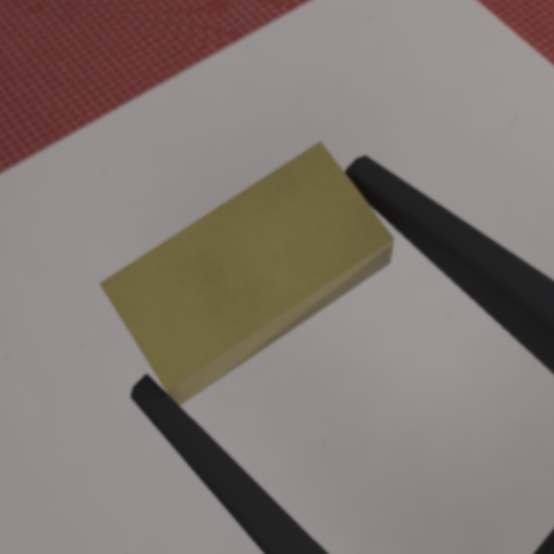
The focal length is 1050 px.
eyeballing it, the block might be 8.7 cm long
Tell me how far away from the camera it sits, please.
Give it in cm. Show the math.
True span ≈ 7.0 cm
Edge pixels: (137, 345), (361, 196)
Span in the image = √((361 − 137)² + (345 − 196)²) = 269 px
Distance = focal length × true span ÷ span in the image = 1050 × 7.0 ÷ 269 = 27.3 cm
